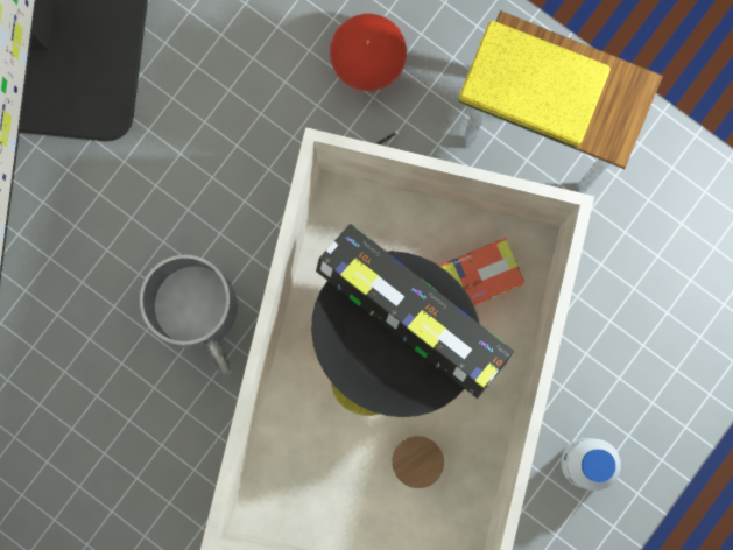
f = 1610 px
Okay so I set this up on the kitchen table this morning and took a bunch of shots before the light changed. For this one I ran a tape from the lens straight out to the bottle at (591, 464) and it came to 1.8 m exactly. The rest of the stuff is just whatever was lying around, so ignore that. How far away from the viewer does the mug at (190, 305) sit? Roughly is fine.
1.9 m
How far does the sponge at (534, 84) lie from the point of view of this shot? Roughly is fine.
1.7 m
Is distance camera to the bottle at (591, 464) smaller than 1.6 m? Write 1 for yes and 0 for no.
0
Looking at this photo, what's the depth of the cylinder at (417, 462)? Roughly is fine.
1.9 m
